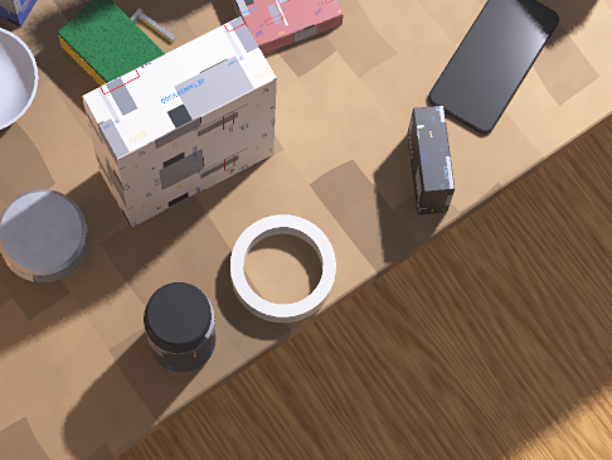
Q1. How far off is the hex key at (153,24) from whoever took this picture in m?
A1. 1.93

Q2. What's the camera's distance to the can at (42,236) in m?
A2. 1.84

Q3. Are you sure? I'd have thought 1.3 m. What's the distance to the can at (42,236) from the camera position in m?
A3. 1.84

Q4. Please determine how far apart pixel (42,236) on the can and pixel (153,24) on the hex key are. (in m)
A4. 0.25

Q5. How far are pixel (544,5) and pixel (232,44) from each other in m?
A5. 0.39

